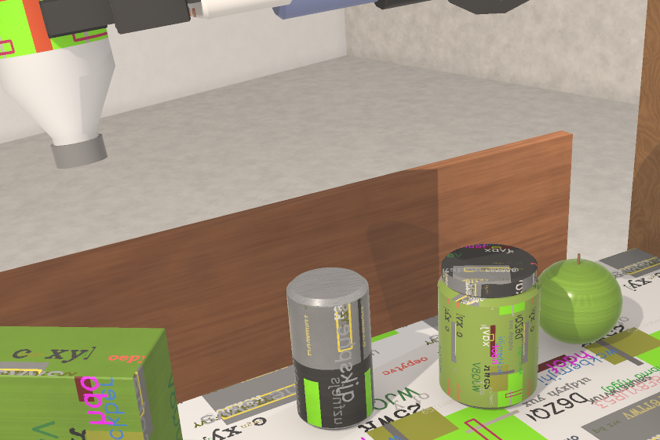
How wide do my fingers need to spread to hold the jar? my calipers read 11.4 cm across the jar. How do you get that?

Real span = 11.4 cm (given)
No estimate is needed, so the answer is 11.4 cm.
